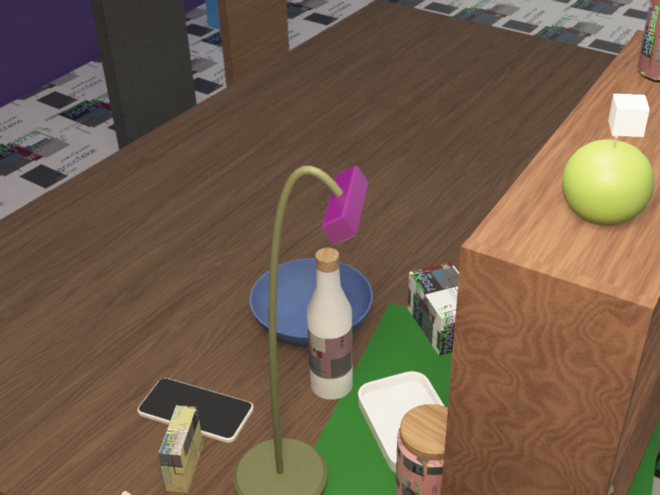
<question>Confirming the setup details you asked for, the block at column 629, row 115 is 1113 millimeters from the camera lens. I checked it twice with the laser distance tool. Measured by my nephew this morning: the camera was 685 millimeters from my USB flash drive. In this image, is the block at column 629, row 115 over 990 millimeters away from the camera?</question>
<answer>yes</answer>
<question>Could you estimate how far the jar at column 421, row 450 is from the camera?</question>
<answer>approx. 1269 millimeters</answer>
